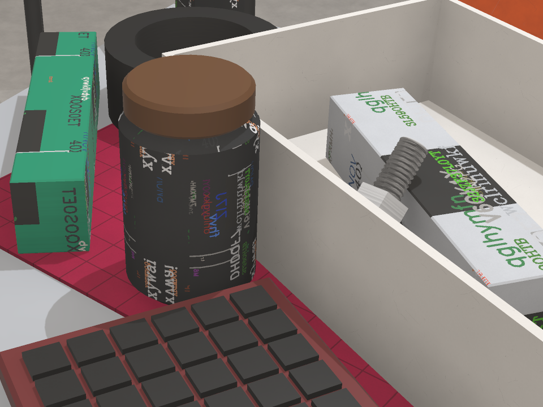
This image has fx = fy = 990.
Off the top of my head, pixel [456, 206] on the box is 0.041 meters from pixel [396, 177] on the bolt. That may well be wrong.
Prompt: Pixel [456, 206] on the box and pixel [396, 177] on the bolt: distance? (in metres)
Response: Around 0.031 meters.

